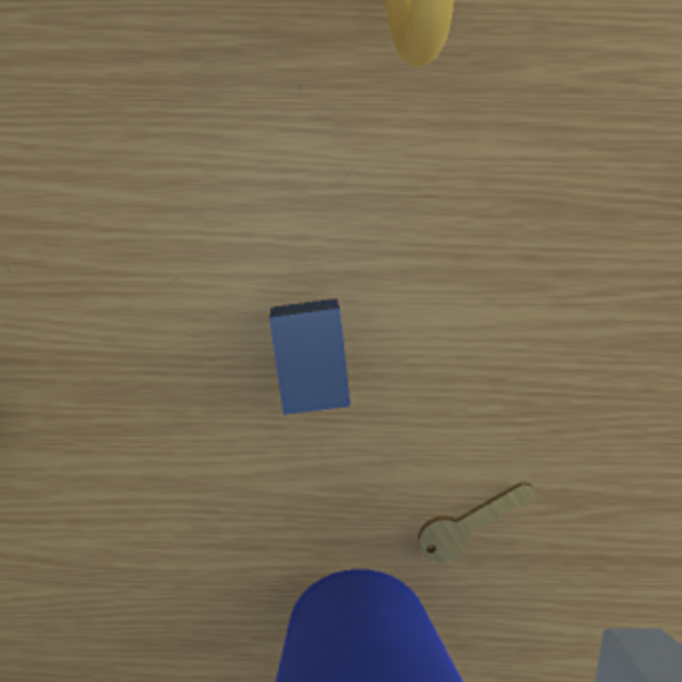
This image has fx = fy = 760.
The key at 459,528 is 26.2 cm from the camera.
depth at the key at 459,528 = 26.2 cm
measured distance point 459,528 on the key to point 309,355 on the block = 8.5 cm
